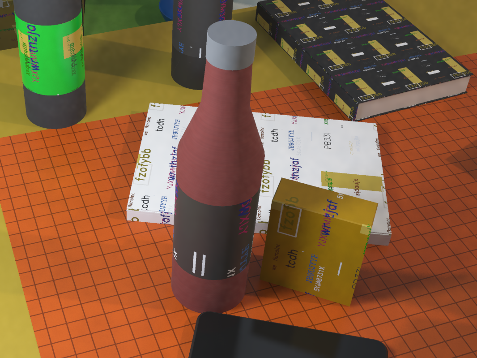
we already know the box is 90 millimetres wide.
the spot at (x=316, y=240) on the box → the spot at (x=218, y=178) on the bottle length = 140 millimetres.
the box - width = 90 millimetres.
